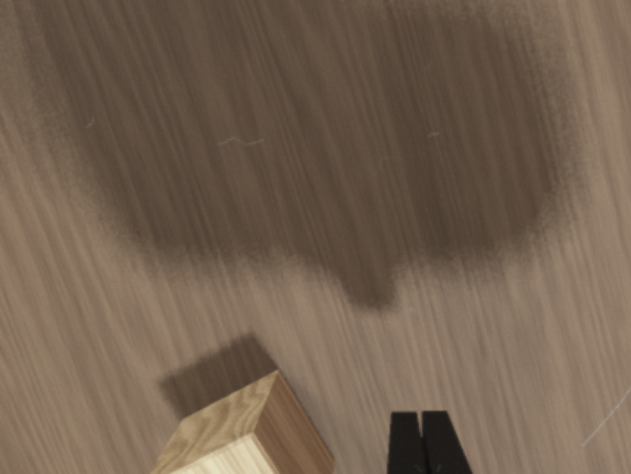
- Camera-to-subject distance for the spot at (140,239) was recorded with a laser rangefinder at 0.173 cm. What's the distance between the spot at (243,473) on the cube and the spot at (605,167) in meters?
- Approx. 0.126 metres.
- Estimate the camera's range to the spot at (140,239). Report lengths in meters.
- About 0.173 metres, going by the photo. Is 0.173 cm a typo?
